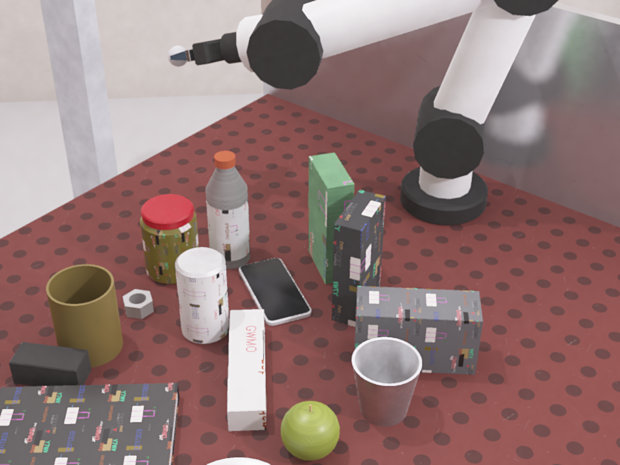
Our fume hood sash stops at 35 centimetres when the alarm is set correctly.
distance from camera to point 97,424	111.6 centimetres
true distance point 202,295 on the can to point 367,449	29.3 centimetres
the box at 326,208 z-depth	130.1 centimetres
